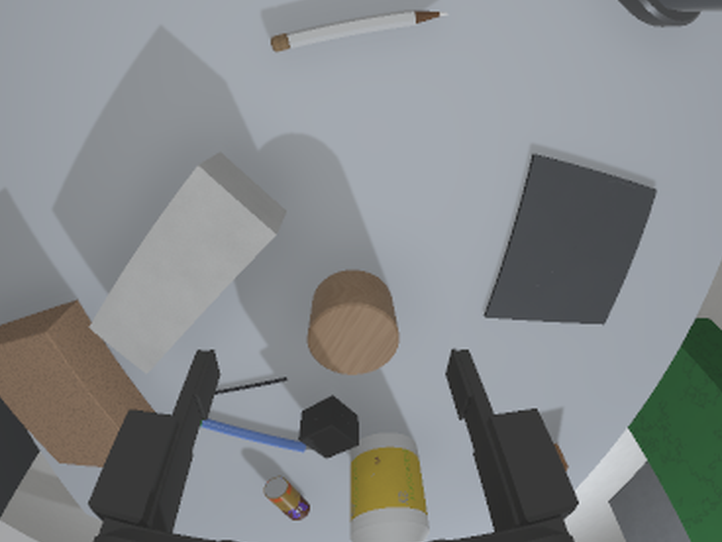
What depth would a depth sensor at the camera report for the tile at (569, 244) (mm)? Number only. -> 214
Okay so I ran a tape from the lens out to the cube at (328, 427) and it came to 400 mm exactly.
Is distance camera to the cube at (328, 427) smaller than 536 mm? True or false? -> True.
